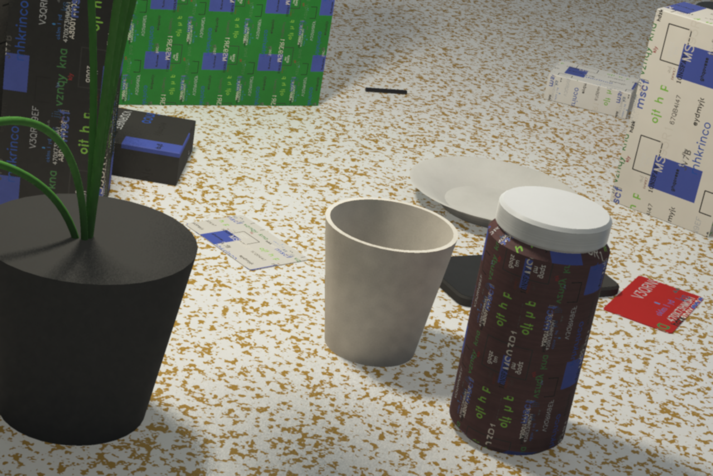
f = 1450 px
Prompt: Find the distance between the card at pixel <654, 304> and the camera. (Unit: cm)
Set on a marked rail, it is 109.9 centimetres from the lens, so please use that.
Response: 109.9 centimetres

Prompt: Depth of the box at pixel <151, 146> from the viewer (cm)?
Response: approx. 115.7 centimetres

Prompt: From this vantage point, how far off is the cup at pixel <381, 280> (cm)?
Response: approx. 90.1 centimetres

